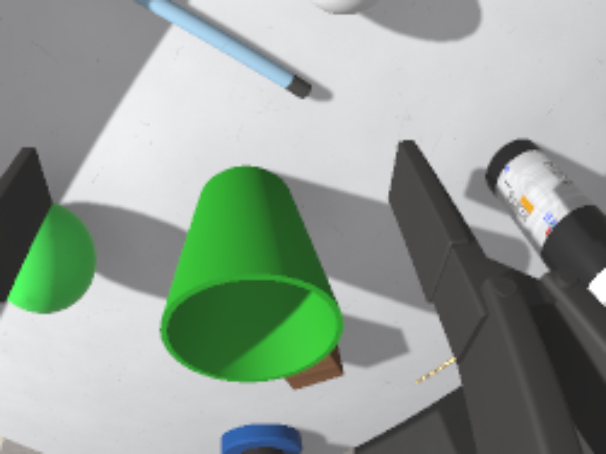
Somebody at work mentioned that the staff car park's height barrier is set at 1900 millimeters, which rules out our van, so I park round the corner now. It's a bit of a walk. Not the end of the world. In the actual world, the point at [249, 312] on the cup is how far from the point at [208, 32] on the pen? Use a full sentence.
Taking depth into account, the point at [249, 312] on the cup and the point at [208, 32] on the pen are 147 millimeters apart.
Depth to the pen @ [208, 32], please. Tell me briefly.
The pen @ [208, 32] sits 191 millimeters from the camera.
